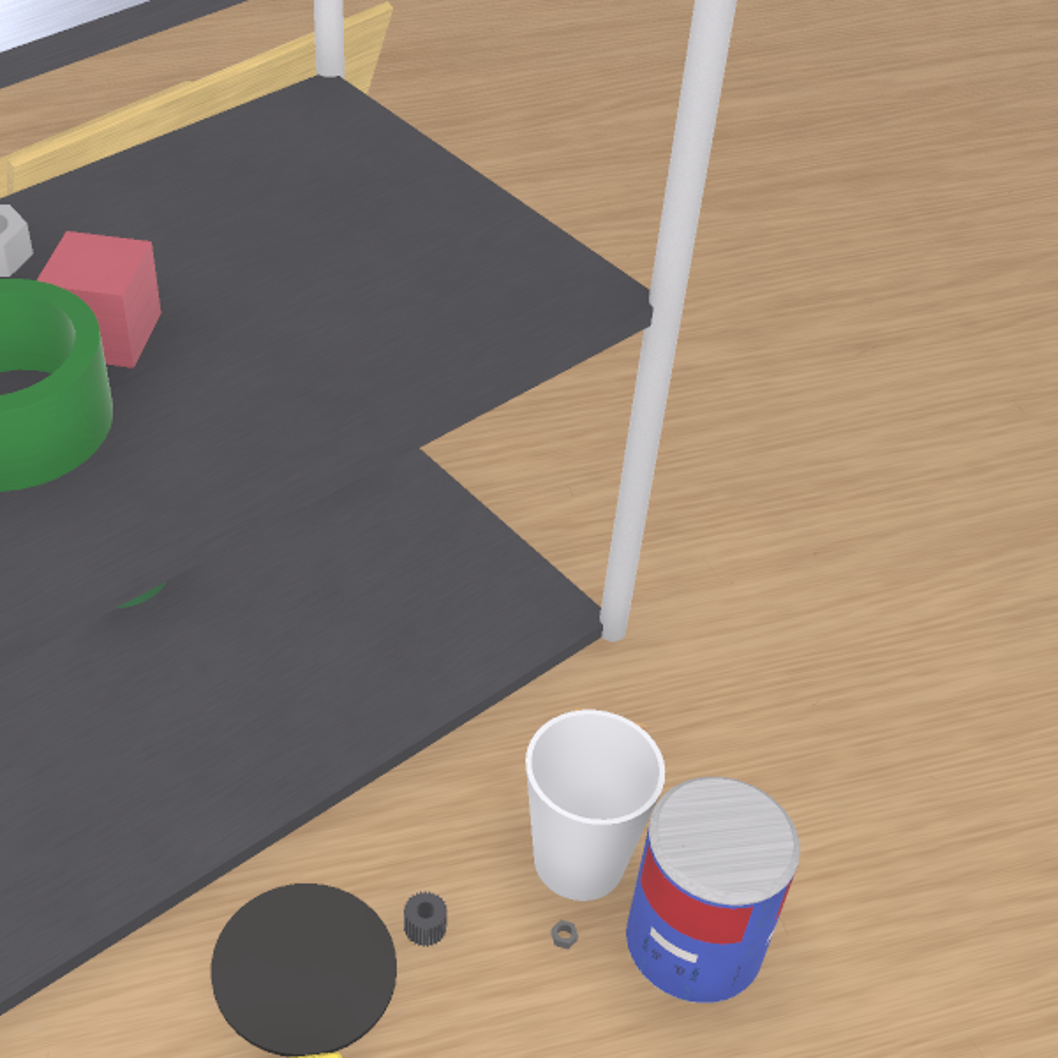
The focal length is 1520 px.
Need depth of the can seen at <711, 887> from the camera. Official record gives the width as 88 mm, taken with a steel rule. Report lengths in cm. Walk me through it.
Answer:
True span ≈ 8.8 cm (your figure)
Endpoints: (641, 867), (778, 912)
Span in pixels = √((778 − 641)² + (912 − 867)²) = 144 px
Depth = focal length × true span ÷ span in pixels = 1520 × 8.8 ÷ 144 = 92.9 cm
